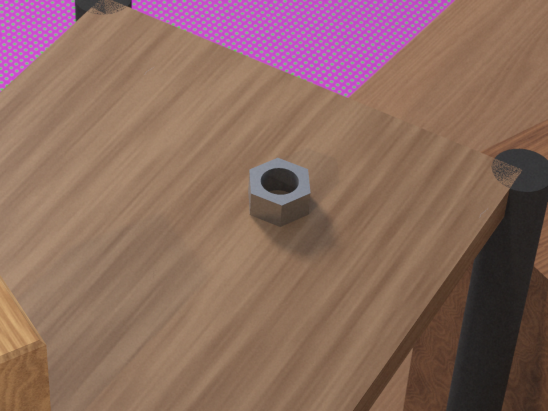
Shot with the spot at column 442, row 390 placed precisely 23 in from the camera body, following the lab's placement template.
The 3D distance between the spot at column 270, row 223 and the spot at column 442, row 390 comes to 6.4 in.
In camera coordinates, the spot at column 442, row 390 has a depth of 23 in.
